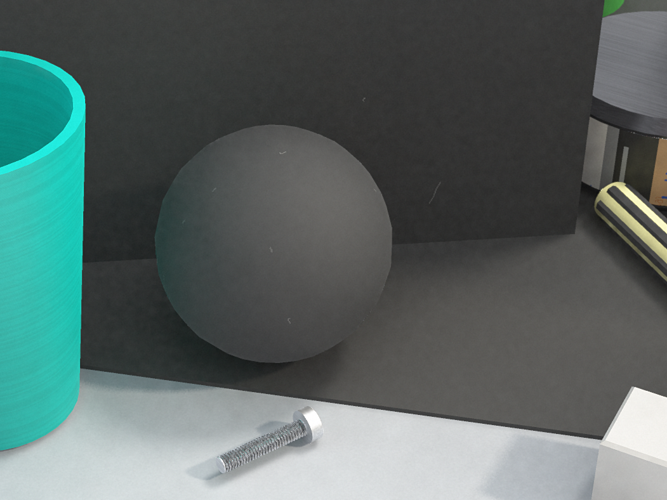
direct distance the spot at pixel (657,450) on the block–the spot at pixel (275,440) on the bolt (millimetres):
100
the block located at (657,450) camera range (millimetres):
366
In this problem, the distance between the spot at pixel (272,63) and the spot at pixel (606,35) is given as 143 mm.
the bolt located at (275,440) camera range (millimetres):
395
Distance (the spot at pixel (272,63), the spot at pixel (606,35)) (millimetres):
143
